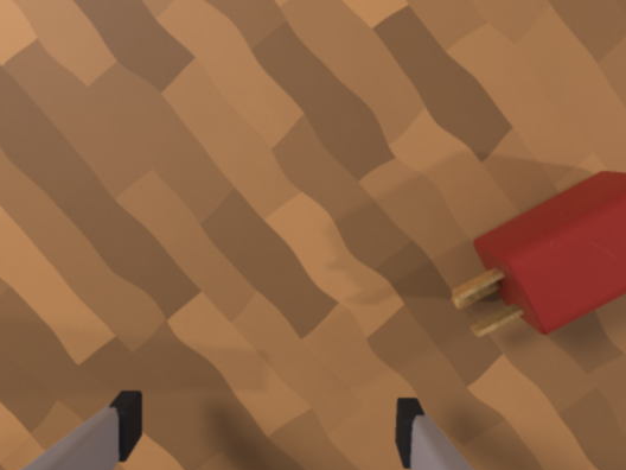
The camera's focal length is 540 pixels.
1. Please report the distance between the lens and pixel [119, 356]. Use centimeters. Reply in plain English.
Its depth is about 18.8 cm.
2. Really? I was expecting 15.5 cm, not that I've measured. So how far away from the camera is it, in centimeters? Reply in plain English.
Close to 18.8 cm.
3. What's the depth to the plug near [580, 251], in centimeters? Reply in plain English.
14.6 cm.
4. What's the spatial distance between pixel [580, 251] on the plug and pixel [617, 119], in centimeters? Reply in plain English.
Roughly 5.7 cm.
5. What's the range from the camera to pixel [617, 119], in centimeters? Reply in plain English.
That's 17.5 cm.
